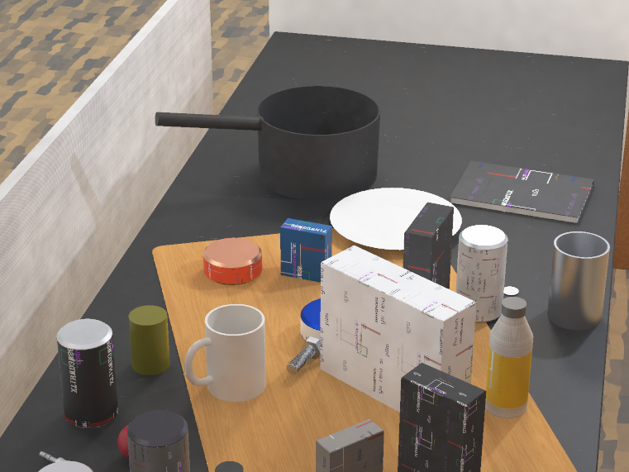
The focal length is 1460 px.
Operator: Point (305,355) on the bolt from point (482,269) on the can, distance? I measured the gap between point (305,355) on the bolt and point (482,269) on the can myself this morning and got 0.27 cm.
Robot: That 0.27 cm doesn't fit this picture. I'd estimate 0.27 m.
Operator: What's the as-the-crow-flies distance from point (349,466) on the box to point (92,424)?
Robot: About 0.35 m
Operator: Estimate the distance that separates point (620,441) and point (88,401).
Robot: About 1.36 m
